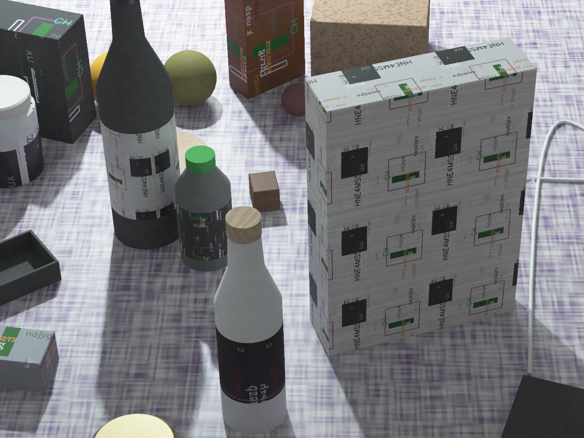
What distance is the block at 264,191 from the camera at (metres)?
1.58 m
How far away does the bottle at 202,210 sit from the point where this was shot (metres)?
1.48 m
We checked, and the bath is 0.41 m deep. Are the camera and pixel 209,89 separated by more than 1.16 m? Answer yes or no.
Yes
